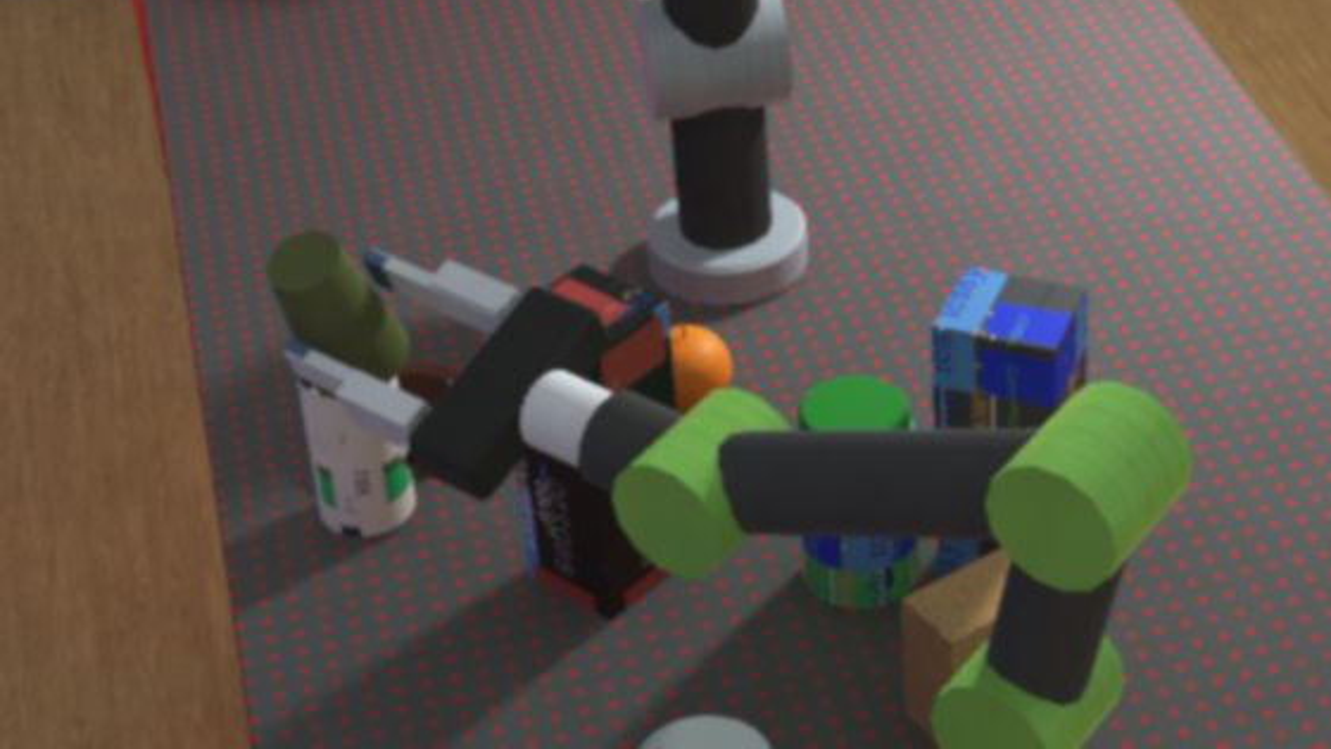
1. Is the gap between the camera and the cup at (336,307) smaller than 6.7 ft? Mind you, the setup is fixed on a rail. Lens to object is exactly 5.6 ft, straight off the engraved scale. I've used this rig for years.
Yes
